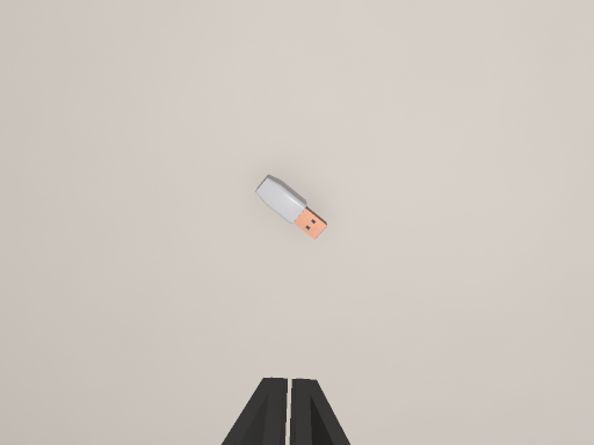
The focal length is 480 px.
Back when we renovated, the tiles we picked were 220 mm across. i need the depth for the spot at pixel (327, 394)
approx. 235 mm
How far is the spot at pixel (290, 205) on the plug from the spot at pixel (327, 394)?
approx. 100 mm
